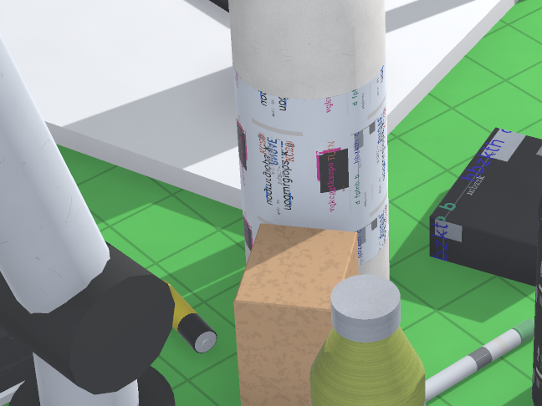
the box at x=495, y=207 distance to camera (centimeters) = 118
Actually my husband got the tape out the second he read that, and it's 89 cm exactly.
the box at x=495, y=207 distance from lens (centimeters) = 89
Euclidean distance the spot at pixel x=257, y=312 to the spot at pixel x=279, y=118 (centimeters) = 7
